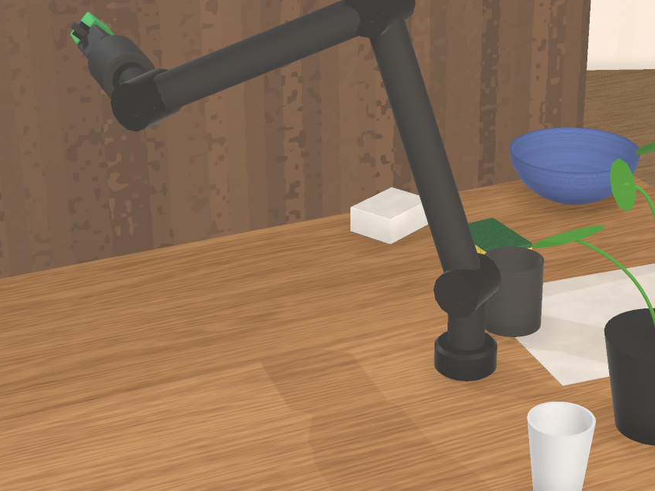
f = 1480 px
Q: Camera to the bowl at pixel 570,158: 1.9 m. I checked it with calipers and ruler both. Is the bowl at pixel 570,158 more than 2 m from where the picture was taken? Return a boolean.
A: false
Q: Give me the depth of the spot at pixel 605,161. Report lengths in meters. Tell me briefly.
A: Depth: 1.9 m.
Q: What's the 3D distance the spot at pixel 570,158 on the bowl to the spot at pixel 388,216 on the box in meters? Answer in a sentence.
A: It comes to 0.3 m.
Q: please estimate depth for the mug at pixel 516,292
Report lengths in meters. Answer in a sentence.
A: That's 1.5 m.
